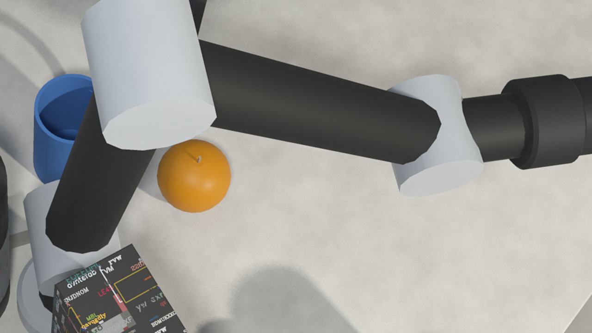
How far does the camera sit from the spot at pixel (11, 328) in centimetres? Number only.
104.2

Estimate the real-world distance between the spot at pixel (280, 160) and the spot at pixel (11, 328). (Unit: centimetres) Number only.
29.1

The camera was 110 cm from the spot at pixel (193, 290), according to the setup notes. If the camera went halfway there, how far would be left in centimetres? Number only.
55

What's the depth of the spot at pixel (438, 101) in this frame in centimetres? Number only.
90.6

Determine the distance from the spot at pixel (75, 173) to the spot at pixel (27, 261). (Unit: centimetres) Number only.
30.3

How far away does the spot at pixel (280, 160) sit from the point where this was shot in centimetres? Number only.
117

